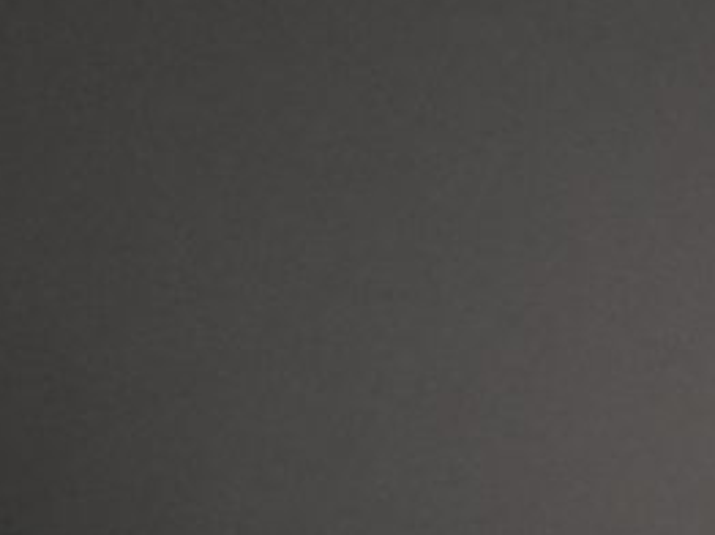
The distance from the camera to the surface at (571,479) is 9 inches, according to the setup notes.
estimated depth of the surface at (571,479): 9 inches
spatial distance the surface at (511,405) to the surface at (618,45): 4 inches
